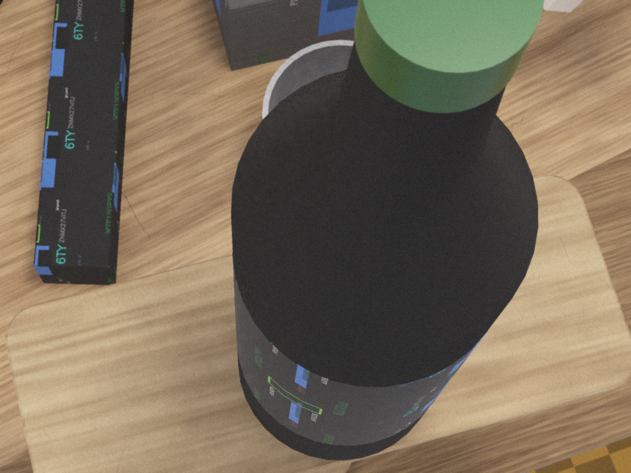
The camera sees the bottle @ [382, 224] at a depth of 280 millimeters.
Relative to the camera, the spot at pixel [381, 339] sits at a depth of 310 millimeters.
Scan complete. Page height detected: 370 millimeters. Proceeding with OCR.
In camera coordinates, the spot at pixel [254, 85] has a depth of 796 millimeters.
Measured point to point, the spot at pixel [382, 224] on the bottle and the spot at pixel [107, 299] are 248 millimeters apart.
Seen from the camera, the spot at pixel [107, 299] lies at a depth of 508 millimeters.
